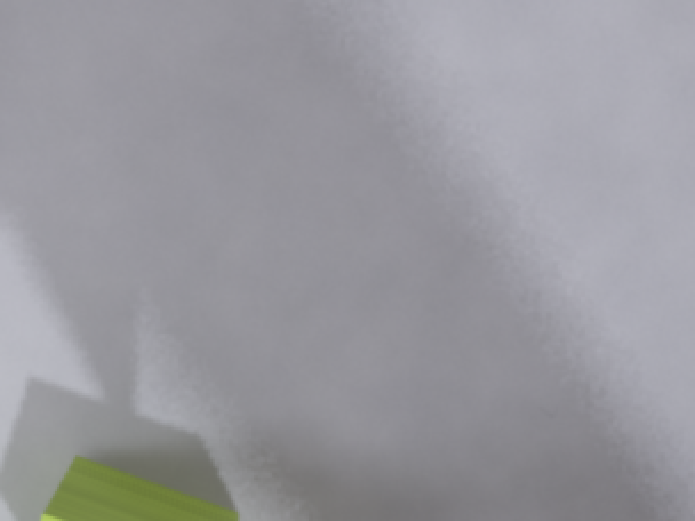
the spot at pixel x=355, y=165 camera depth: 9.4 inches
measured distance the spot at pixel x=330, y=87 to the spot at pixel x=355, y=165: 0.7 inches
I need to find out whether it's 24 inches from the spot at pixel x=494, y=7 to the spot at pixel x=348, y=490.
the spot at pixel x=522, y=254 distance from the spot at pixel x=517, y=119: 1.2 inches
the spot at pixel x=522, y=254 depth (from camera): 9.7 inches
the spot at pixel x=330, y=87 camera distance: 9.3 inches
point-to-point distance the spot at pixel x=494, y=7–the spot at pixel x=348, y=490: 4.6 inches
